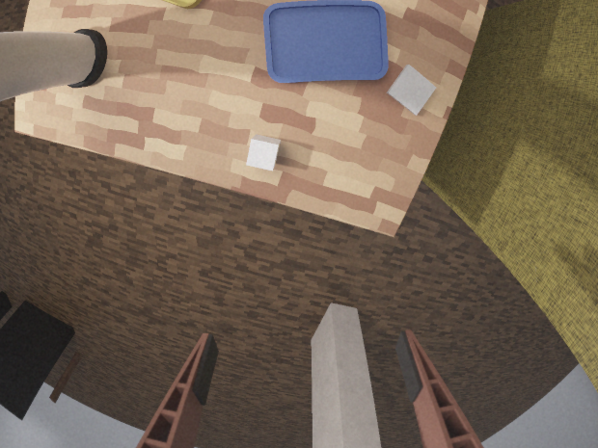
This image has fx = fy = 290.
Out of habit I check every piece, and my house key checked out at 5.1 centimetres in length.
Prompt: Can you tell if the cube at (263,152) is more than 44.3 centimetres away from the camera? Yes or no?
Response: no

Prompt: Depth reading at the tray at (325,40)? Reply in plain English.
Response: 29.2 centimetres from the camera.

